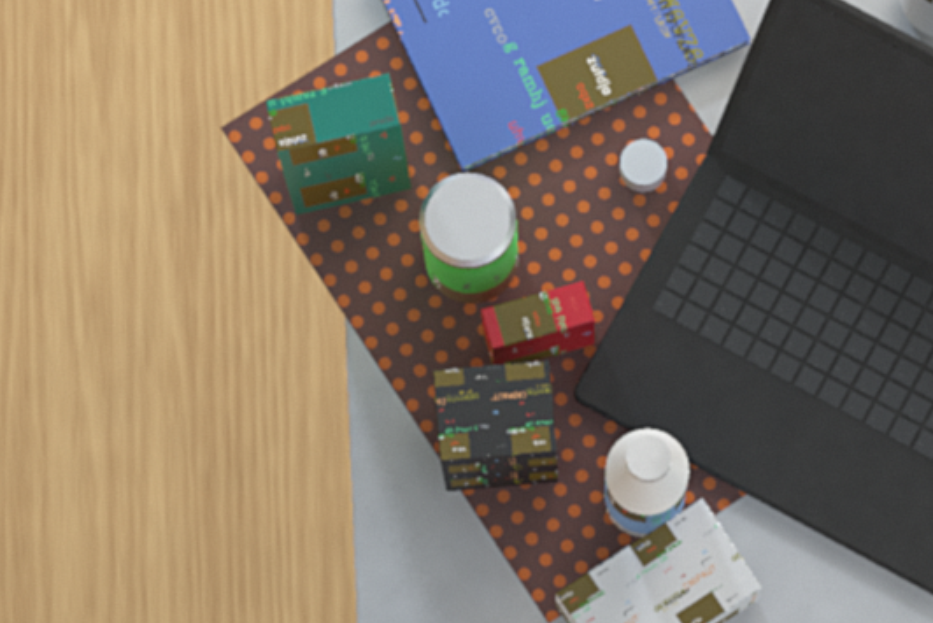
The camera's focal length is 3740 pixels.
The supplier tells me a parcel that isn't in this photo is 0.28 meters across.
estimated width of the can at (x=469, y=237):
0.06 meters
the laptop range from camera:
2.66 meters
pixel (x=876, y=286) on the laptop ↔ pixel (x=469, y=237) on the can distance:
0.31 meters
